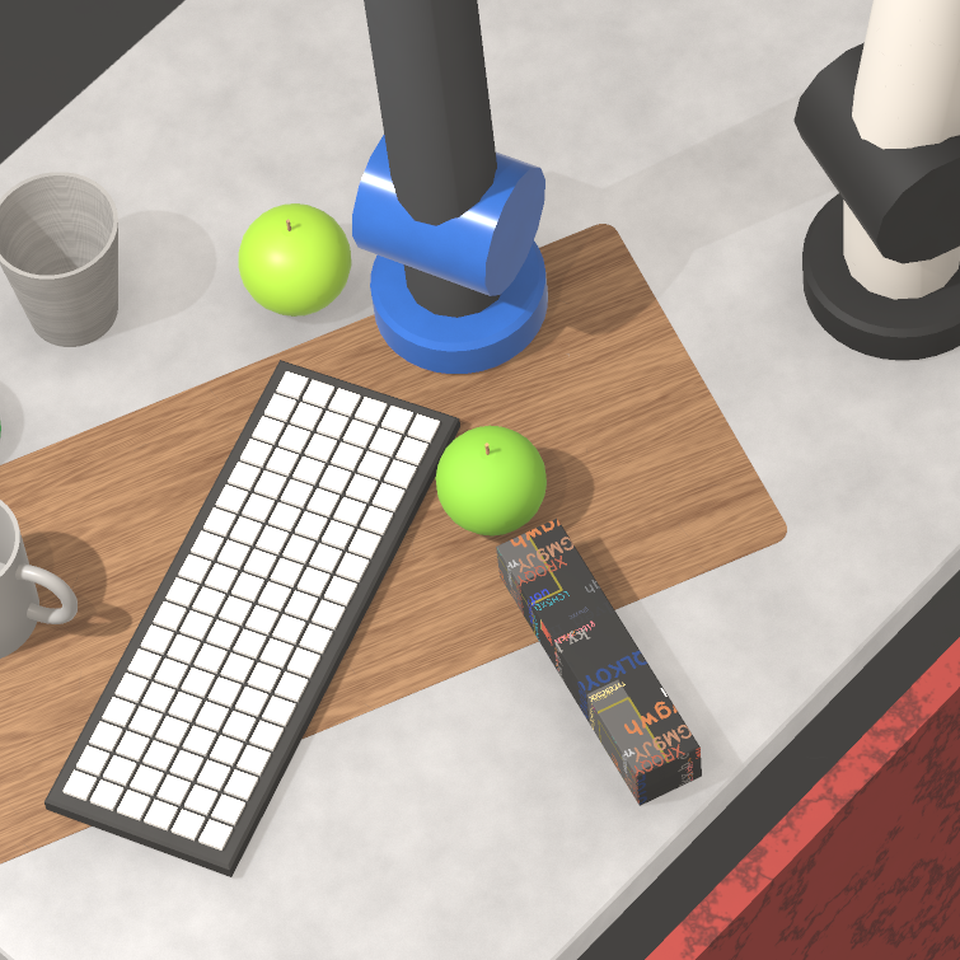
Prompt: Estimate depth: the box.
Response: 294 cm

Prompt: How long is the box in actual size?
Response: 20 cm

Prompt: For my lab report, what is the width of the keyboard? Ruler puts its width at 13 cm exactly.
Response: 13 cm

